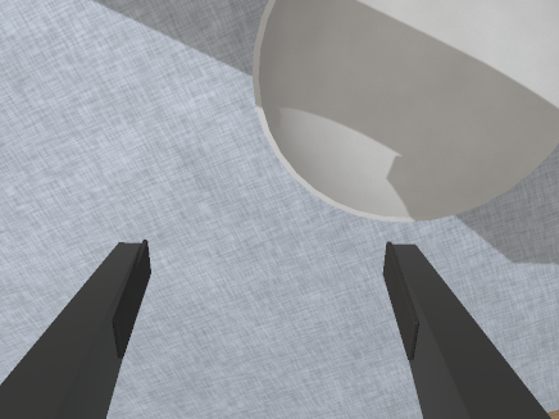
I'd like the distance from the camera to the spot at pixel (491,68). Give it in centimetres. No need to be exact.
Approximately 30 centimetres.
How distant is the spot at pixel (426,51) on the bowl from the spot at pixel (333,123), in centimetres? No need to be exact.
Approximately 6 centimetres.
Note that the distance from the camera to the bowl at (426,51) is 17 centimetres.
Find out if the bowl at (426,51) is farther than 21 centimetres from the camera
No.
